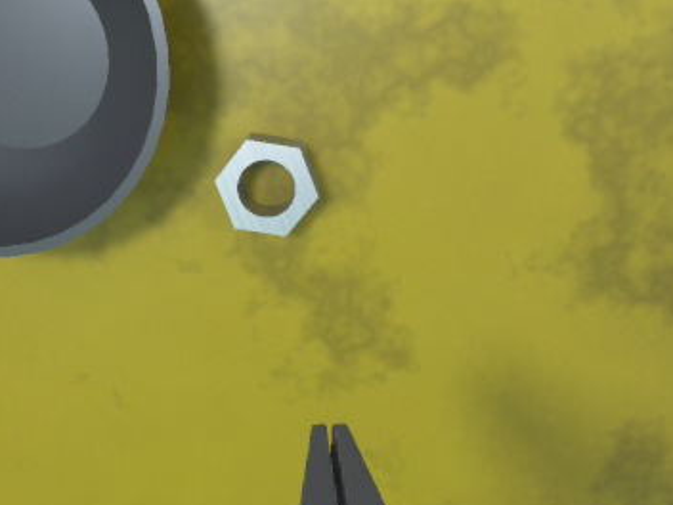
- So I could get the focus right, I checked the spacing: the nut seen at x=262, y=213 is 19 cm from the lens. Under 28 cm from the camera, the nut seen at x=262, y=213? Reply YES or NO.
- YES
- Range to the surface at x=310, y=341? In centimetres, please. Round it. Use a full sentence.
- Along the camera's viewing axis, the surface at x=310, y=341 is 21 cm out.
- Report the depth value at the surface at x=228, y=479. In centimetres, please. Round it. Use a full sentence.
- The depth of the surface at x=228, y=479 is 22 cm.
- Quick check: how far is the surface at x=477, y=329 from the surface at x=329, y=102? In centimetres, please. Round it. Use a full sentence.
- Taking depth into account, the surface at x=477, y=329 and the surface at x=329, y=102 are 6 cm apart.
